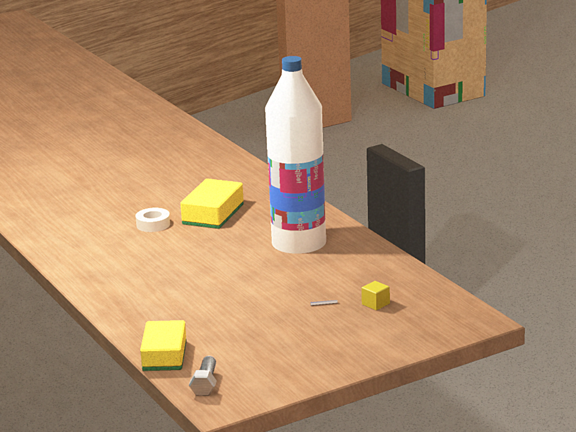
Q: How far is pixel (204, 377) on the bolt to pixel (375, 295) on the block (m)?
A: about 0.33 m
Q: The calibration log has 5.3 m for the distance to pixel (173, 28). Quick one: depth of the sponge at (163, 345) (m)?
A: about 2.1 m
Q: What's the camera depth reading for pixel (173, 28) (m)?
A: 5.3 m
